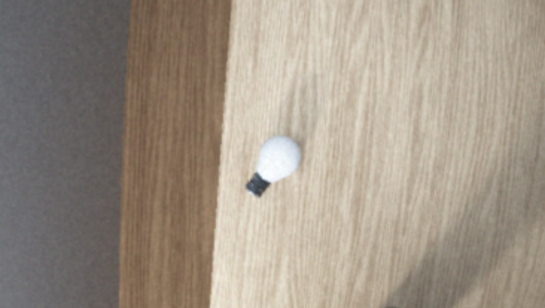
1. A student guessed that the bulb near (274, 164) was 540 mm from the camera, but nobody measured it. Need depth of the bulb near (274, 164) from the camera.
399 mm
